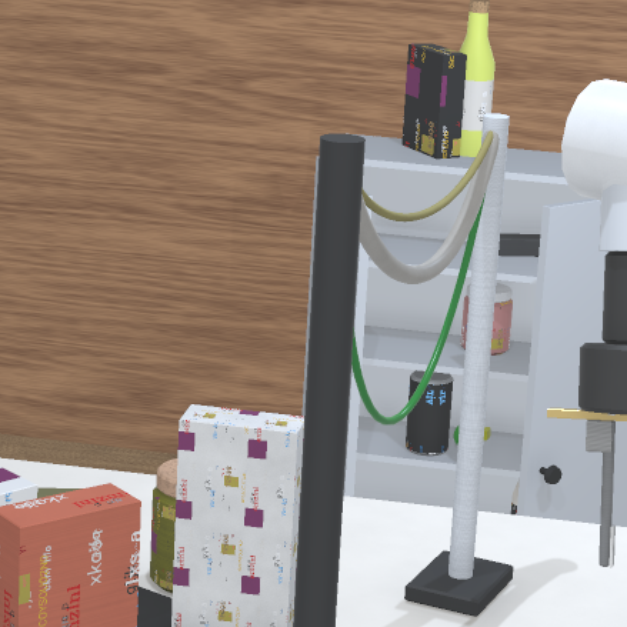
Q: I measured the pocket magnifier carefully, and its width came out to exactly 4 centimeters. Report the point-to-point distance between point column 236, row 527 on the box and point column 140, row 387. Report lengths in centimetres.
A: 247
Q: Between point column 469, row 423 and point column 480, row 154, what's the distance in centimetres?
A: 23
